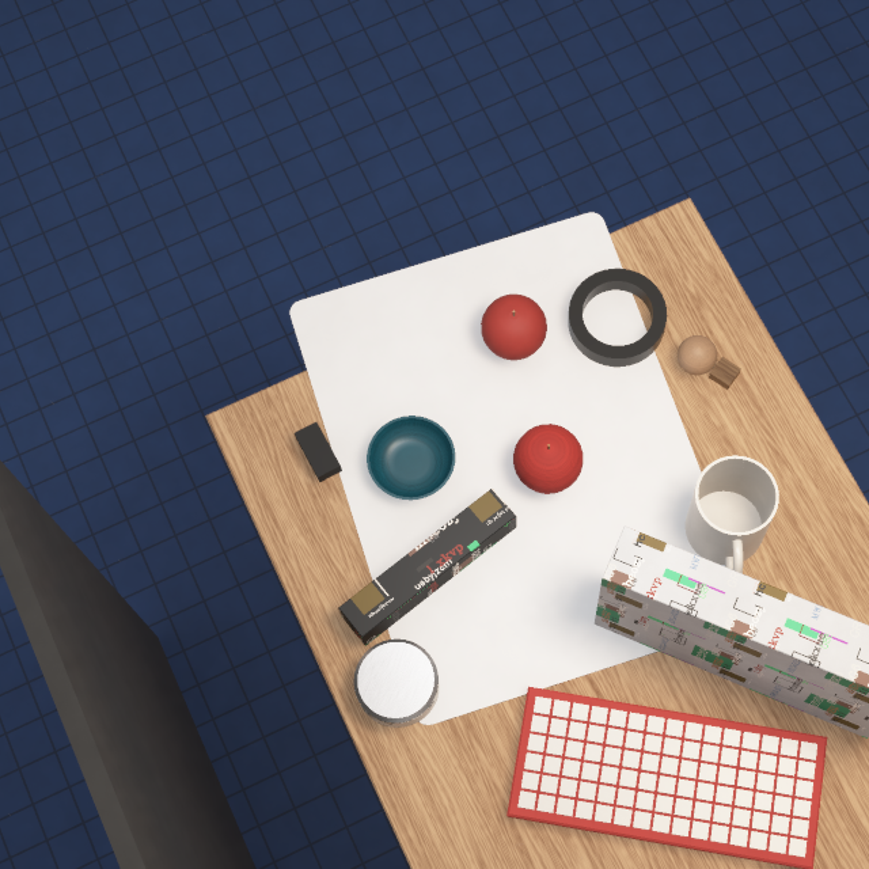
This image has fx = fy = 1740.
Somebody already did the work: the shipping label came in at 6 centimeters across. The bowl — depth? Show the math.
Physical size ≈ 9.3 cm
Opposite edges: (367, 457), (455, 457)
Size in pixels = 455 - 367 = 88 px
Distance from the camera = focal length * physical size / size in pixels = 1740 * 9.3 / 88 = 183.9 cm
